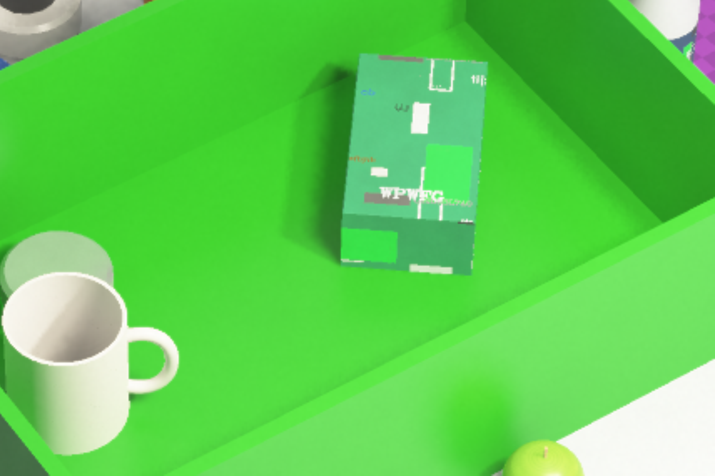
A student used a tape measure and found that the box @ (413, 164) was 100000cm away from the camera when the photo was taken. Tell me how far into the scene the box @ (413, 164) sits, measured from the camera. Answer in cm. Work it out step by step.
100000cm can't be right, so I'll go by the picture.
Real size: about 9.8 cm
Edges: (348, 159), (478, 169)
Size in the image = sqrt((478 - 348)^2 + (169 - 159)^2) = 130 px
Focal length: about 4390 px
Distance from the camera = focal length * real size / size in the image = 4390 * 9.8 / 130 = 330.9 cm
